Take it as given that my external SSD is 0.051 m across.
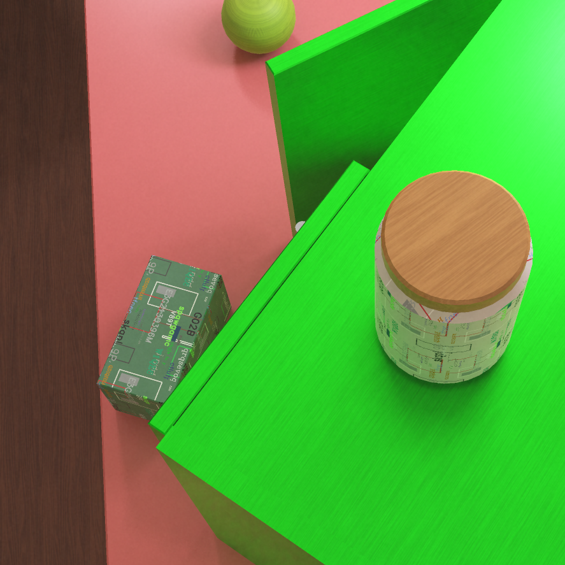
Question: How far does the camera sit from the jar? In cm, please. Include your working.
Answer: True size ≈ 8.6 cm
Endpoints: (374, 276), (529, 276)
Apparent size = 529 - 374 = 155 px
Focal length ≈ 1120 px
Distance = focal length × true size / apparent size = 1120 × 8.6 / 155 = 62.1 cm
